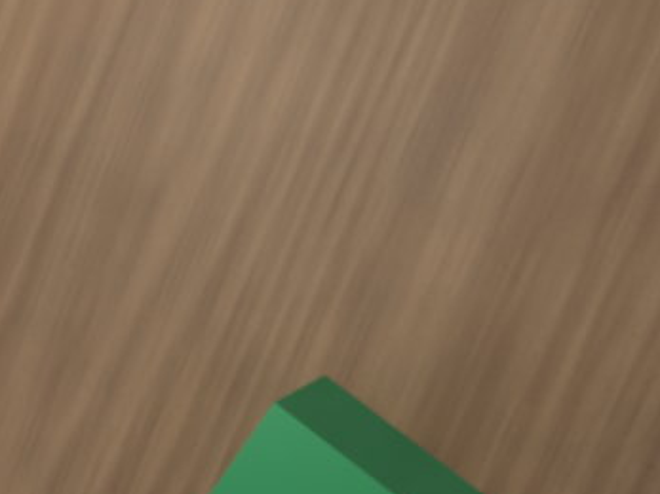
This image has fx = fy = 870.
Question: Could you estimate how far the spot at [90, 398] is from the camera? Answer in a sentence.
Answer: It's about 8.5 inches away.

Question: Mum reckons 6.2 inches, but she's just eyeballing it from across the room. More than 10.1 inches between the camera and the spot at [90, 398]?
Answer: nope

